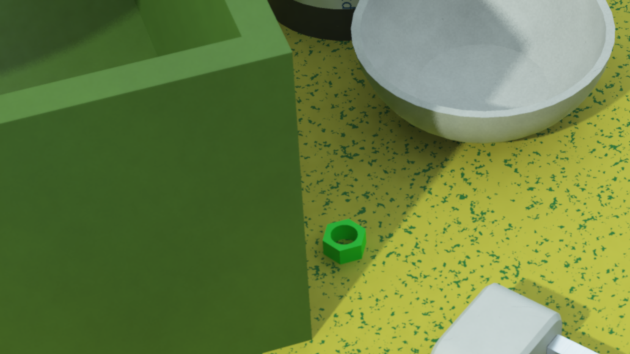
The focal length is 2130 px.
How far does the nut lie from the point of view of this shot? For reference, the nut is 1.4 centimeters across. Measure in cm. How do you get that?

Actual span ≈ 1.4 cm (as stated)
Edges: (322, 241), (365, 241)
Apparent span = 365 − 322 = 43 px
Distance = focal length × actual span ÷ apparent span = 2130 × 1.4 ÷ 43 = 69.3 cm
